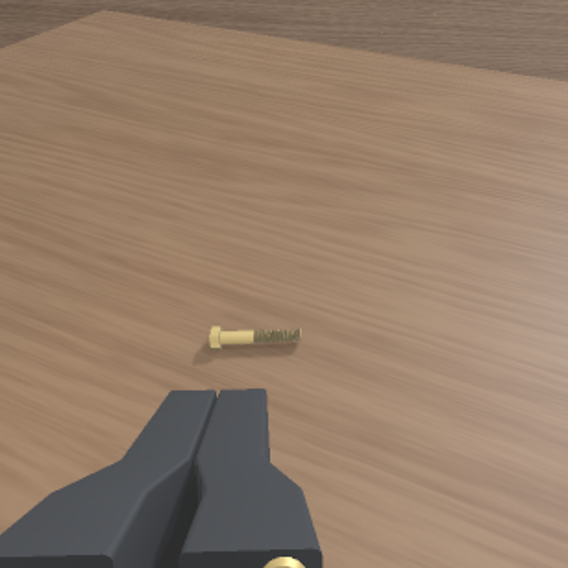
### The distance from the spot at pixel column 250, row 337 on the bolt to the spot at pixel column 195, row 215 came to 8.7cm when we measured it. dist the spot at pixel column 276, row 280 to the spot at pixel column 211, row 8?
38.6cm

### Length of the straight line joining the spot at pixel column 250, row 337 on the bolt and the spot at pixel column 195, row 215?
8.7cm

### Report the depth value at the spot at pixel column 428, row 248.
23.2cm

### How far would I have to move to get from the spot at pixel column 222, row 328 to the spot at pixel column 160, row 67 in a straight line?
26.6cm

